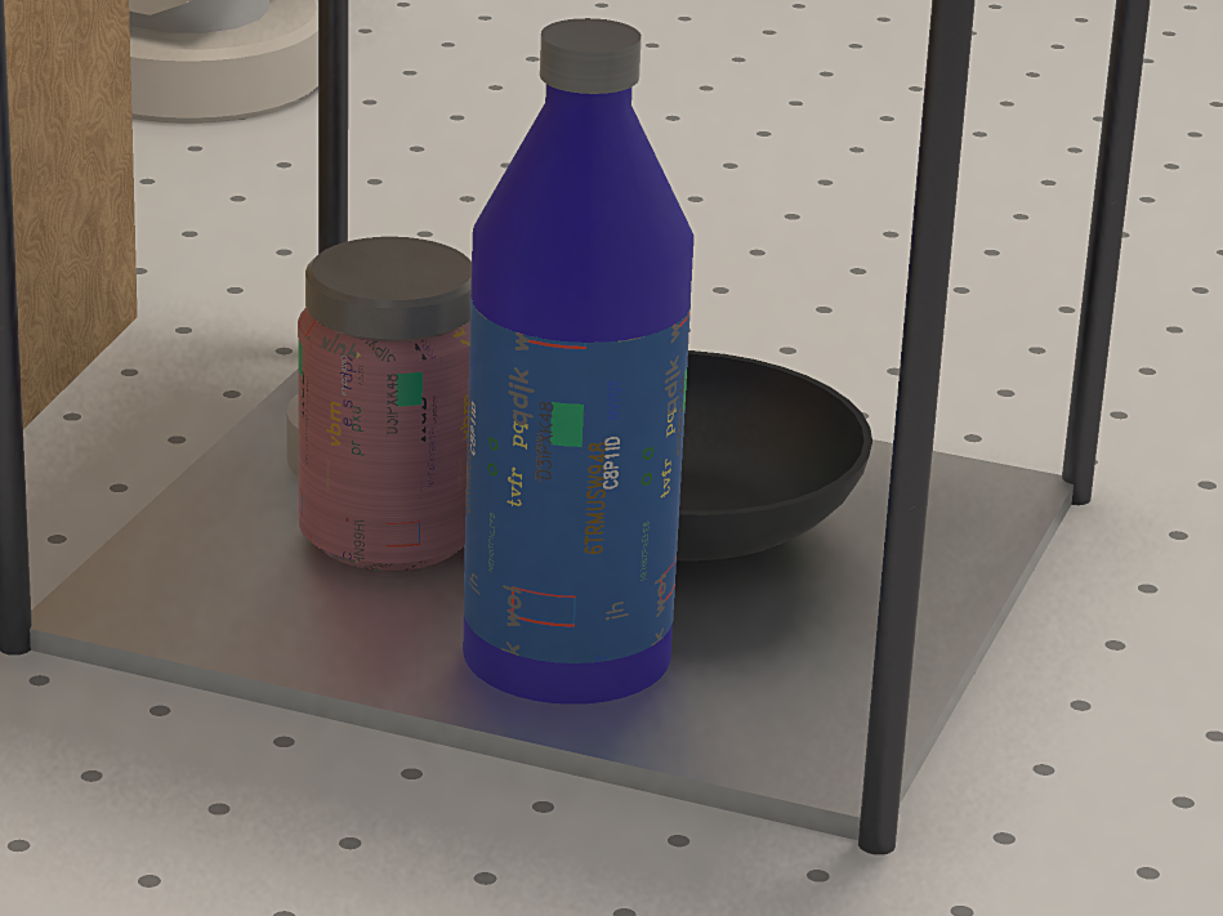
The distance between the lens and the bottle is 104.4cm.
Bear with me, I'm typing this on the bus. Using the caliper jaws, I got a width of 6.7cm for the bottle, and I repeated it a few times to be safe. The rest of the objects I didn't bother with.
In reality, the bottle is 6.7cm wide.
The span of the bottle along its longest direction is 21.8cm.
